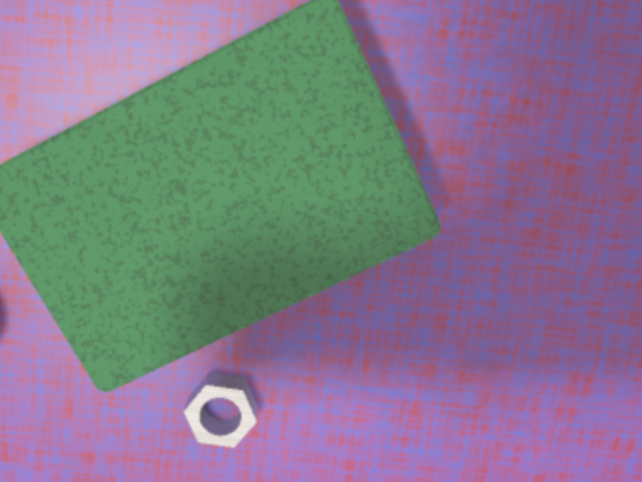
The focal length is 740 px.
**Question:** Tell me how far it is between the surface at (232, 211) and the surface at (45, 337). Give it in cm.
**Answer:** About 8.1cm.

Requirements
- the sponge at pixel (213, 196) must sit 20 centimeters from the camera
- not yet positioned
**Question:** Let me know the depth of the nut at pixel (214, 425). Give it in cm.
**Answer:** About 23.1cm.

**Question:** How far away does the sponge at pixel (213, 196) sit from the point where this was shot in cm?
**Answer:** About 18.9cm.

